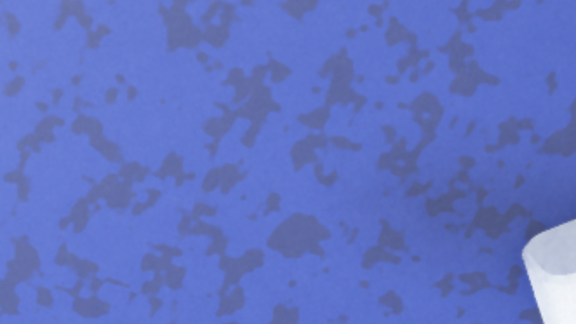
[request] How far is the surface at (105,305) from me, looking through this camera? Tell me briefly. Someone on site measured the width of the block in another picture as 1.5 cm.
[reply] Roughly 21.6 cm from the viewpoint.
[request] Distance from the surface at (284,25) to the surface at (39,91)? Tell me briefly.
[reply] Approximately 5.4 cm.
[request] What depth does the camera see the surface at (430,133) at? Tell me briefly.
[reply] Looks like 21.1 cm.
